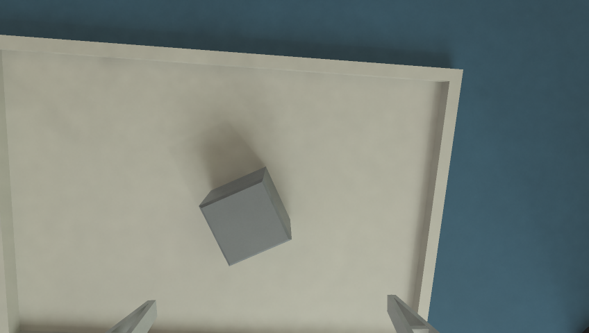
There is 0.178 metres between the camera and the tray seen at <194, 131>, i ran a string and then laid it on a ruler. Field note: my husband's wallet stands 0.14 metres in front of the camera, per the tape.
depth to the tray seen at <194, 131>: 0.178 metres
